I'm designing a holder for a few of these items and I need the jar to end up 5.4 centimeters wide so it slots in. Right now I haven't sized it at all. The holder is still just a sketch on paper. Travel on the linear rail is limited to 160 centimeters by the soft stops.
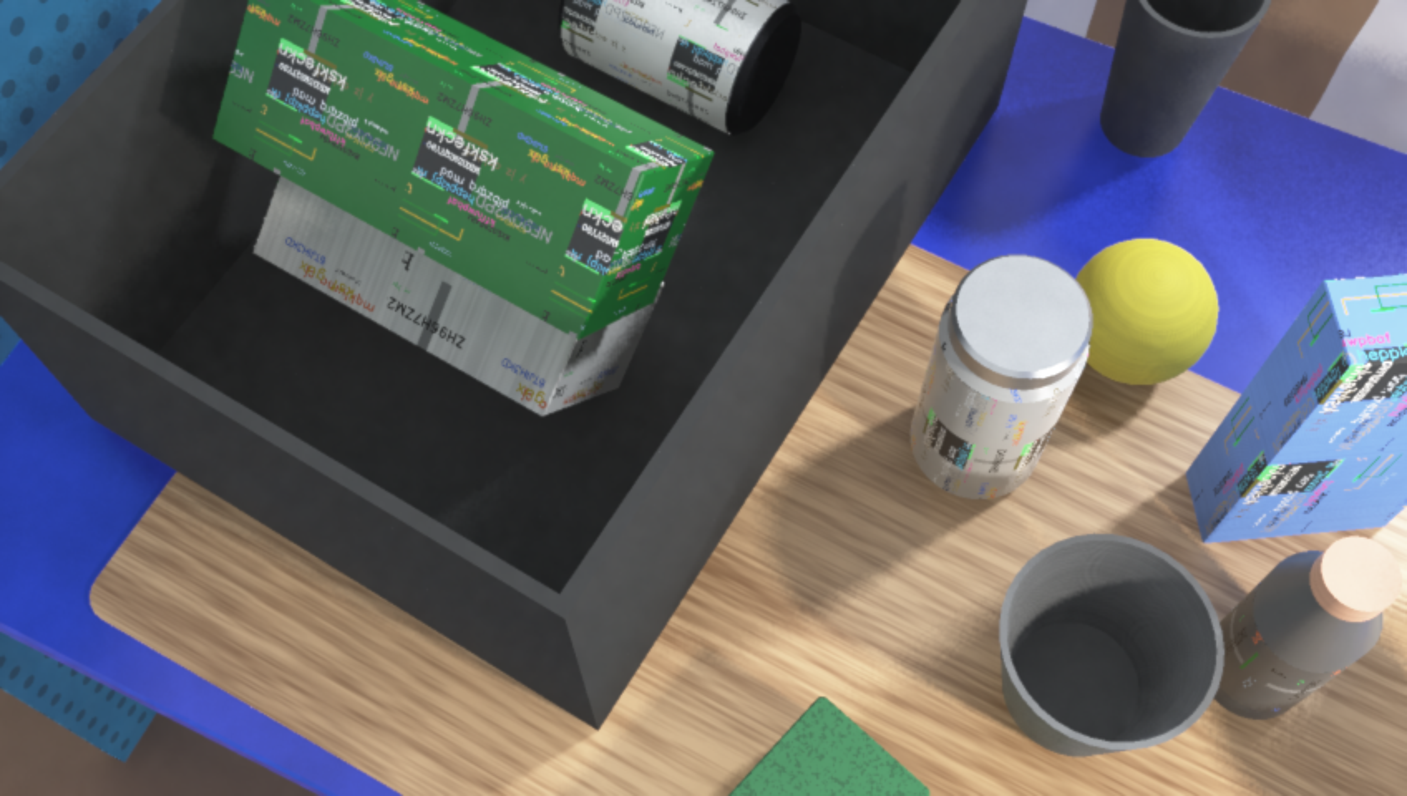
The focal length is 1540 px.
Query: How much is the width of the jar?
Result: 6 centimeters
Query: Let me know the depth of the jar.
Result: 62.4 centimeters
